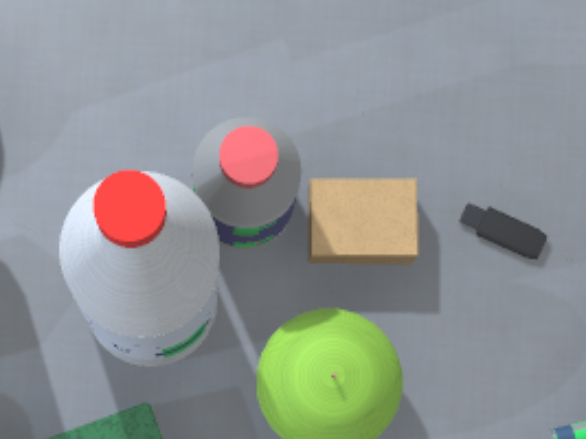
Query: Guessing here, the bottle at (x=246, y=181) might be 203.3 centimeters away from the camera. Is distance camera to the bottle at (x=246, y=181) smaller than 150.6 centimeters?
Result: yes
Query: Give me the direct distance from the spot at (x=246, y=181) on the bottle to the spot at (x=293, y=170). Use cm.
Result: 4.3 centimeters
